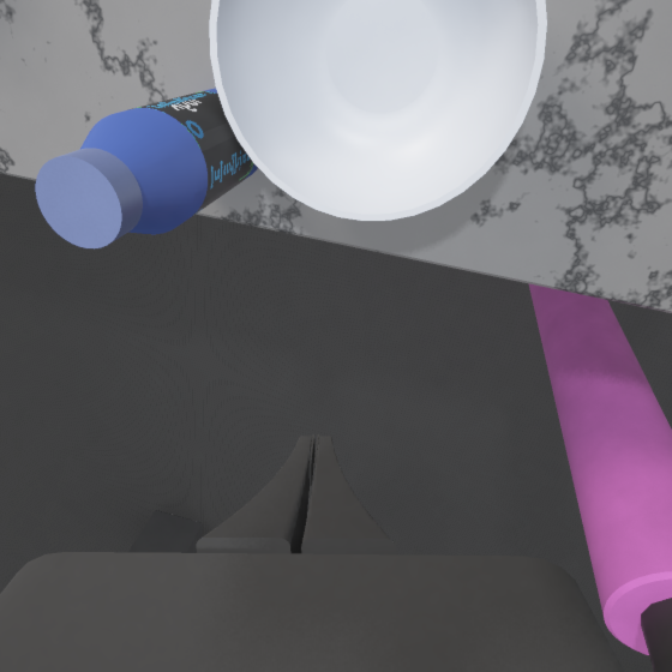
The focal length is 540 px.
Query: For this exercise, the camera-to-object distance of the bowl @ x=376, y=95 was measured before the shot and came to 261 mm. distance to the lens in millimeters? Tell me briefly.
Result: From what you told me, 261 mm.
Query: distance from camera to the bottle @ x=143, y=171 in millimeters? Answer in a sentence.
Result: The depth is 194 mm.
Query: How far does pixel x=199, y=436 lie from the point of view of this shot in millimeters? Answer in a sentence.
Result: The depth is 1732 mm.
